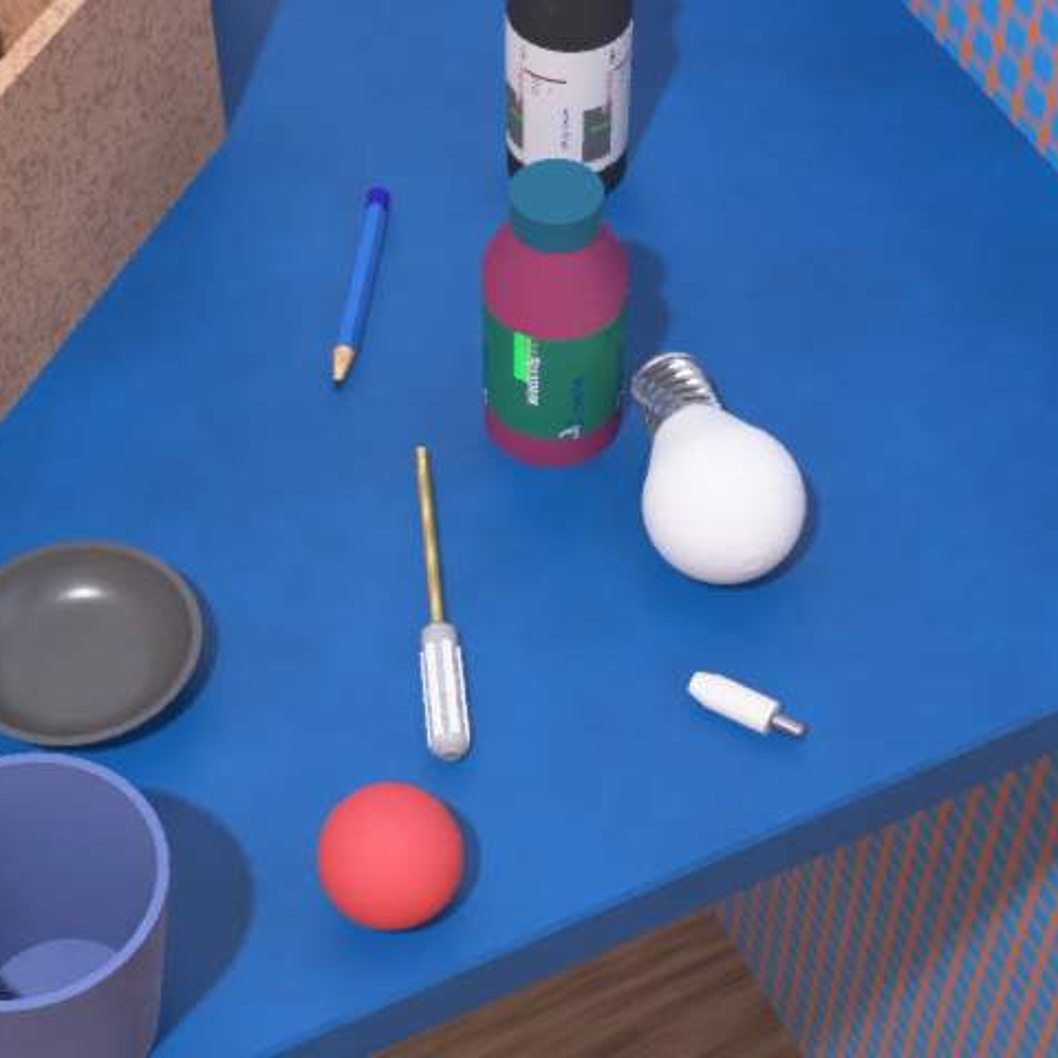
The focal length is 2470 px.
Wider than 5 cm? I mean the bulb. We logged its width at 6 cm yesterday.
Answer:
Yes.
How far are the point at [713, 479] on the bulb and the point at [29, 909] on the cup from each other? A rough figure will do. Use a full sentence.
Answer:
Measured in 3D, the distance from the point at [713, 479] on the bulb to the point at [29, 909] on the cup is 32 cm.
